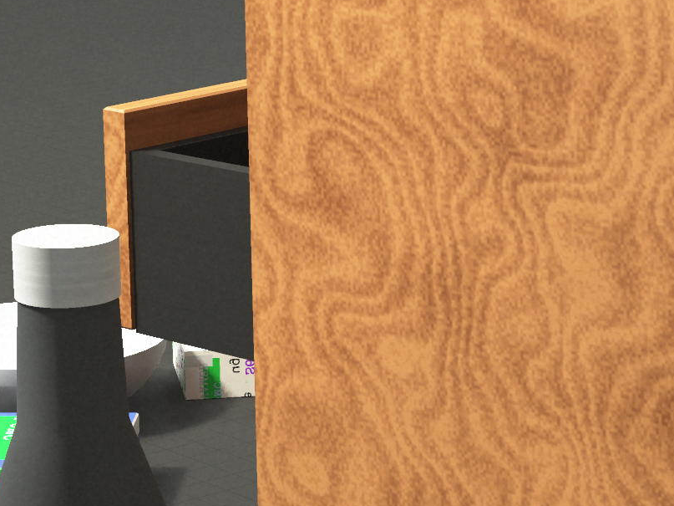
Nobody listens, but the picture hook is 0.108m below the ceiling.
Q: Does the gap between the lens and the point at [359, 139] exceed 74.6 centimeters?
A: yes
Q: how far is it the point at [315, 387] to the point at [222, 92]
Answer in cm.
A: 16.2 centimeters
